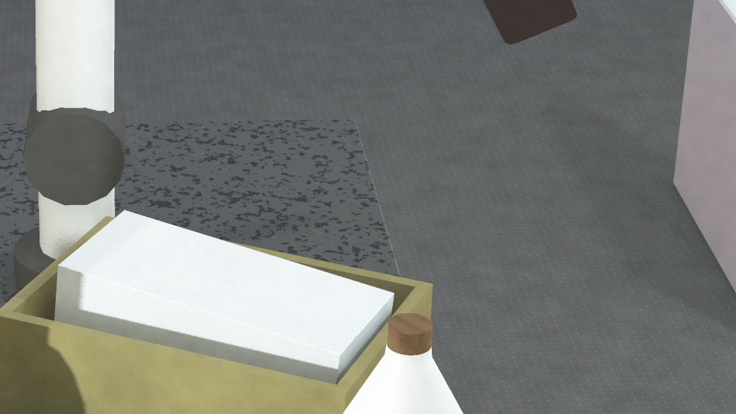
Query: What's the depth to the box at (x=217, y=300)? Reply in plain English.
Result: 5.9 ft from the camera.
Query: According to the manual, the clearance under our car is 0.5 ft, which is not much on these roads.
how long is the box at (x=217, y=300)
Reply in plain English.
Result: 0.9 ft.
